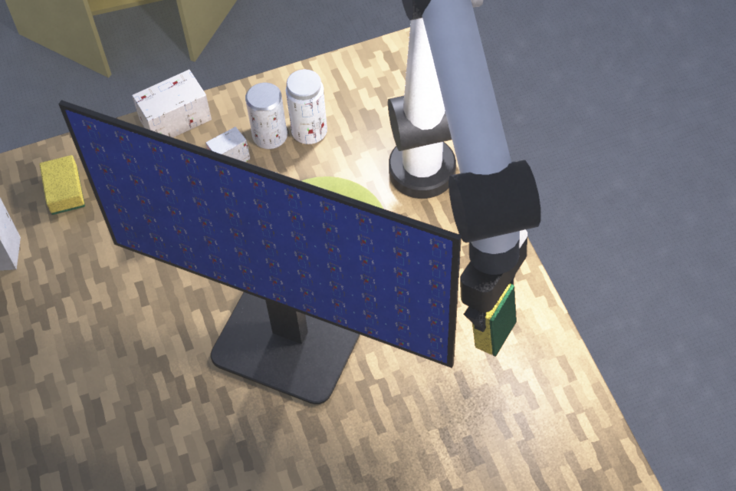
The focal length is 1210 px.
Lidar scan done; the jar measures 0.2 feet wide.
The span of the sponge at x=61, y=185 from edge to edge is 0.2 feet.
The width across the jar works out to 0.2 feet.
